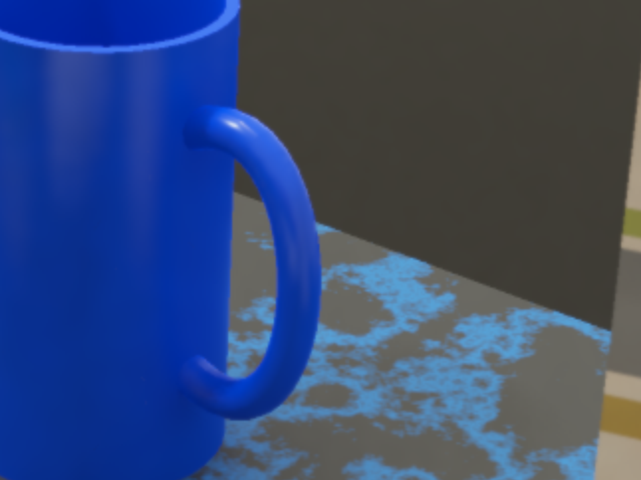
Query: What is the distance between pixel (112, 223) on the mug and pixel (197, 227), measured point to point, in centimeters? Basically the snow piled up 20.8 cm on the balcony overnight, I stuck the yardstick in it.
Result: About 2.3 cm
